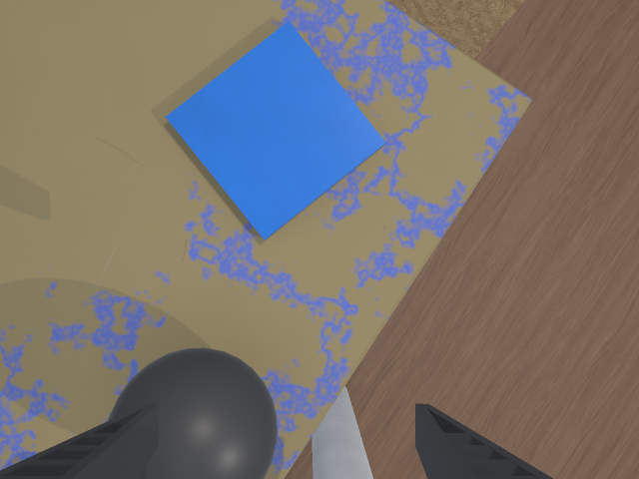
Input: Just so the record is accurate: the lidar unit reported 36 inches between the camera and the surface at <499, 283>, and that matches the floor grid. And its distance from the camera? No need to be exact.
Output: I'll go with the given 36 inches.
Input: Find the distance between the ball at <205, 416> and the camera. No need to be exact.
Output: The camera is 5 inches from the ball at <205, 416>.
